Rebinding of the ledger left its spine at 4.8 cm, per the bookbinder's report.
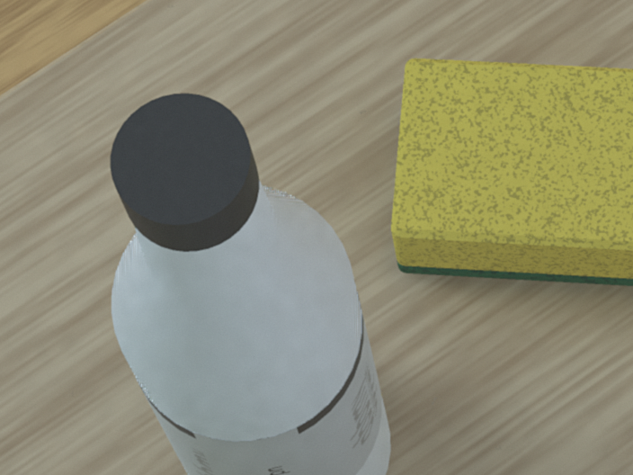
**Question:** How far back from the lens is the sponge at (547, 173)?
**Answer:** 76.1 cm

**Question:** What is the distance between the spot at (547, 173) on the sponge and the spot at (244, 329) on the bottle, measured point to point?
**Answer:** 17.5 cm

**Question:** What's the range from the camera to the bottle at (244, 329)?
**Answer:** 61.2 cm

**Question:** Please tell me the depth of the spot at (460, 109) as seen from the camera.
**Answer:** 77 cm

